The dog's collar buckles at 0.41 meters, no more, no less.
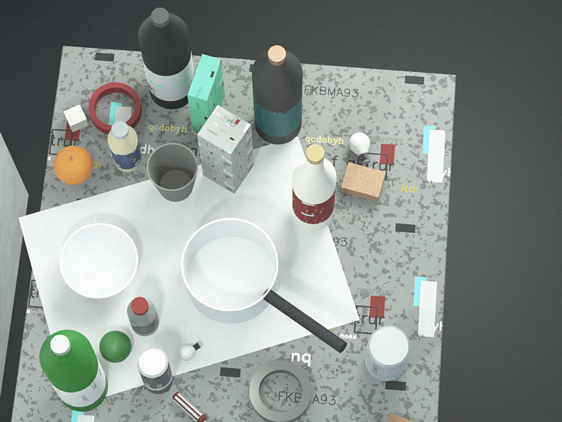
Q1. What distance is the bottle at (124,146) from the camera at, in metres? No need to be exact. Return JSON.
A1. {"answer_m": 2.9}

